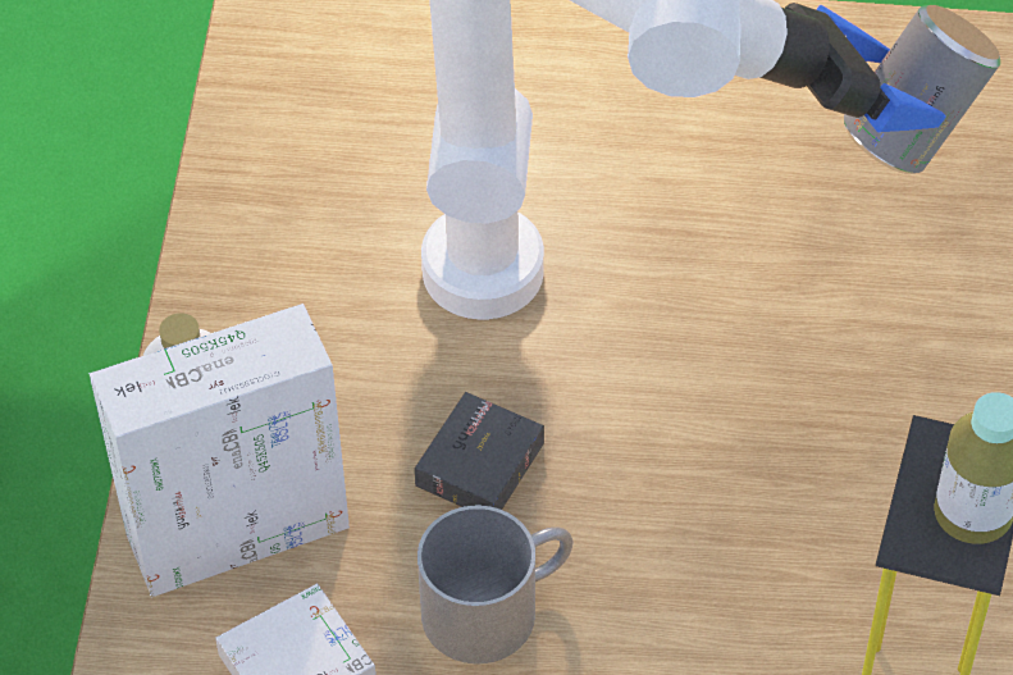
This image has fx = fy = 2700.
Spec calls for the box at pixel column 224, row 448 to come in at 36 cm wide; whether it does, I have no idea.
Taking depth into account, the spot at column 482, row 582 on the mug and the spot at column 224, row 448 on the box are 24 cm apart.
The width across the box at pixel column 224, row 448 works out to 17 cm.
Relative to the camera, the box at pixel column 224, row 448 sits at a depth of 195 cm.
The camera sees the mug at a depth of 207 cm.
